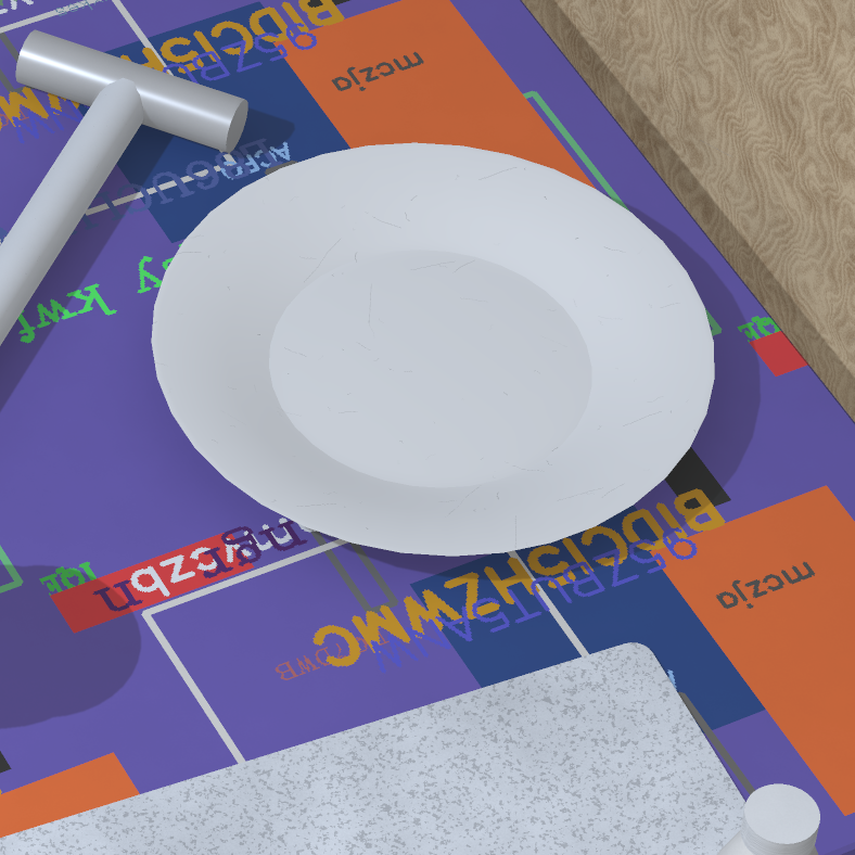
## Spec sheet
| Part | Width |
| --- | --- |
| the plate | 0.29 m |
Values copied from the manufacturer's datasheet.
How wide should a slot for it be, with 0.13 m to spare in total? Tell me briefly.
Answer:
It works out to 0.42 m.
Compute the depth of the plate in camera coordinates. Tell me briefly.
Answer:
2.75 m.
